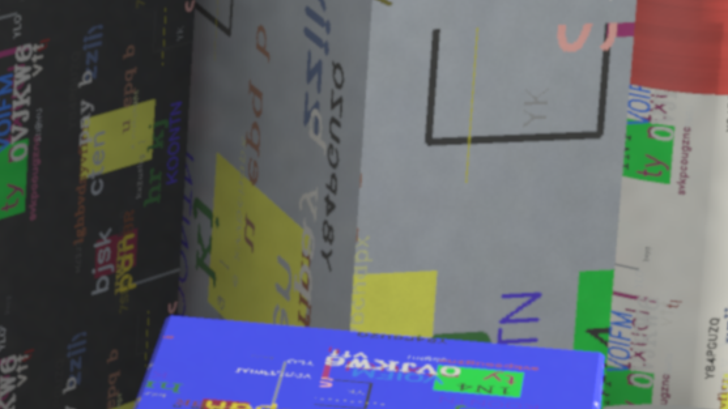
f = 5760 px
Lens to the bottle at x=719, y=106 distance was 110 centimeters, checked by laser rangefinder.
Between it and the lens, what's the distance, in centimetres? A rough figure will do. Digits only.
110
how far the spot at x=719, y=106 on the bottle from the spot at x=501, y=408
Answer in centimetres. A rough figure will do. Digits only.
39
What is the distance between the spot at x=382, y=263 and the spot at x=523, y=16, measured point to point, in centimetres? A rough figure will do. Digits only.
4
